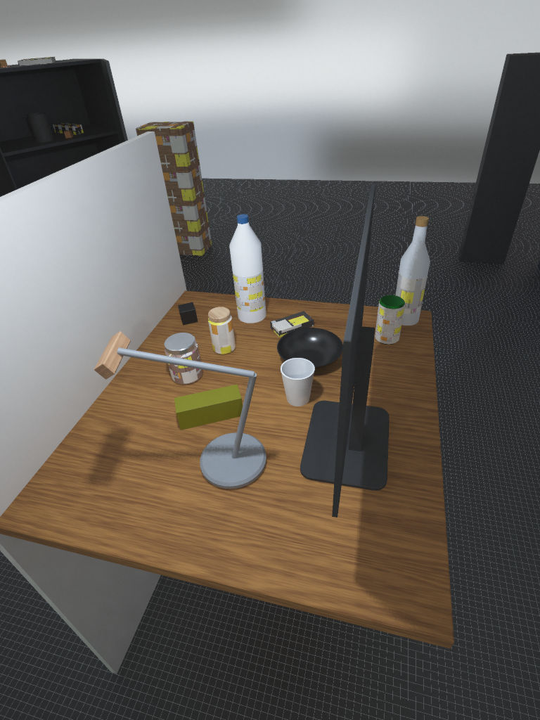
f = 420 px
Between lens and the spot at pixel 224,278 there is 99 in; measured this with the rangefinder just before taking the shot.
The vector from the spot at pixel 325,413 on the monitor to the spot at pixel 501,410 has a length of 45 in.
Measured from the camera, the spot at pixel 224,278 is 99 in away.
